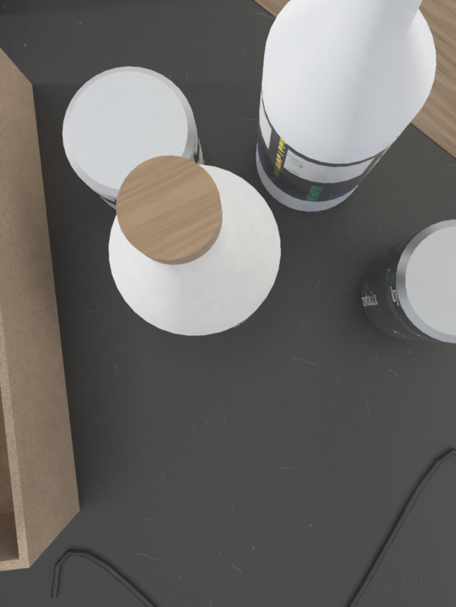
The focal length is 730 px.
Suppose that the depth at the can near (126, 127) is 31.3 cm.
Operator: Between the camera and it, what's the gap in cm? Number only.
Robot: 31.3
